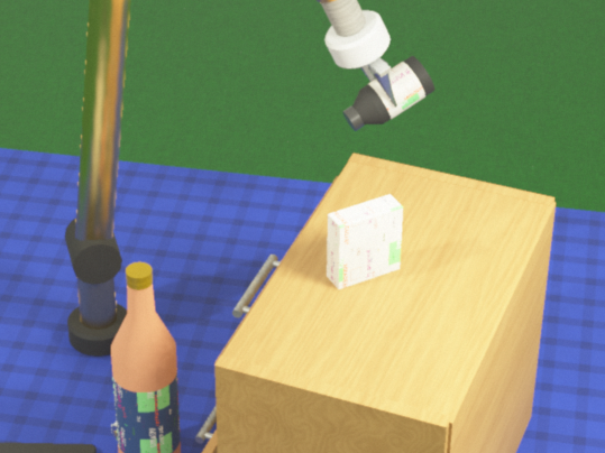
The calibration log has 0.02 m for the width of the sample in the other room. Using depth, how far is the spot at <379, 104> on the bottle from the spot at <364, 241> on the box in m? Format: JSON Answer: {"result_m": 0.37}
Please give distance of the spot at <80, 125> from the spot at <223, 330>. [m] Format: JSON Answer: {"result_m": 1.71}
